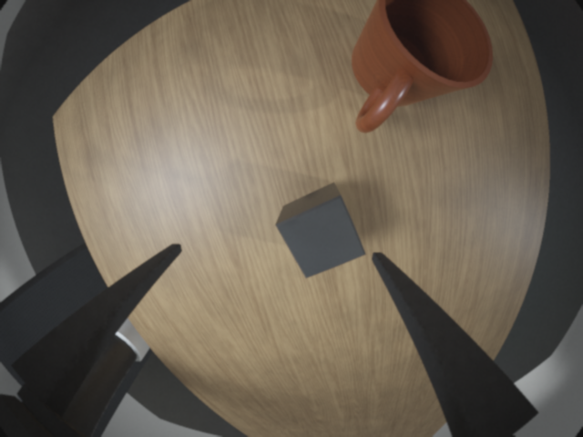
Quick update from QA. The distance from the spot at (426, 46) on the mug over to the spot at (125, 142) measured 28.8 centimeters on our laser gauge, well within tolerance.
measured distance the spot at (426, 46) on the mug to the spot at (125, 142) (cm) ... 28.8
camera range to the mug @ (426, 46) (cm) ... 11.3
